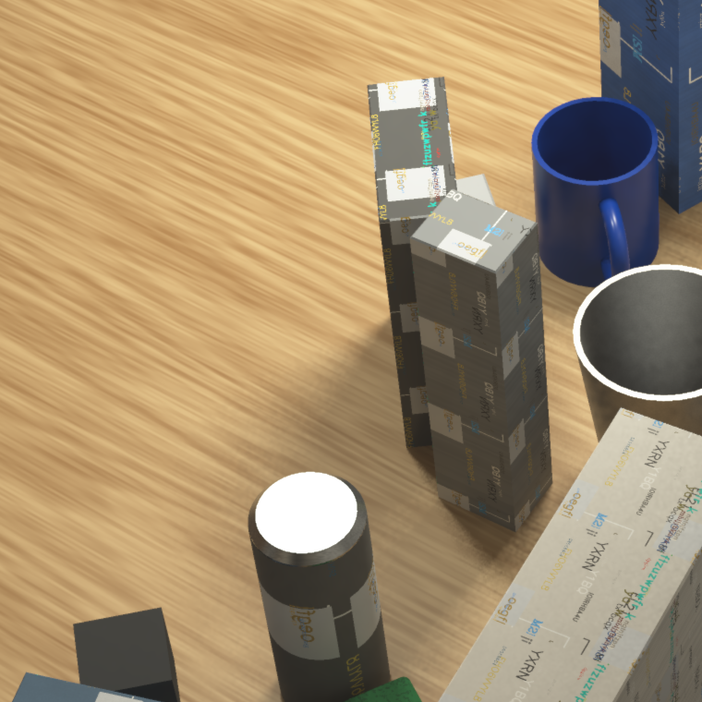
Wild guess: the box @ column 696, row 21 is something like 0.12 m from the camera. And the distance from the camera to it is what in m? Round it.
1.36
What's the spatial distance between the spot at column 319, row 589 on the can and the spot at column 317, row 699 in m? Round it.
0.09
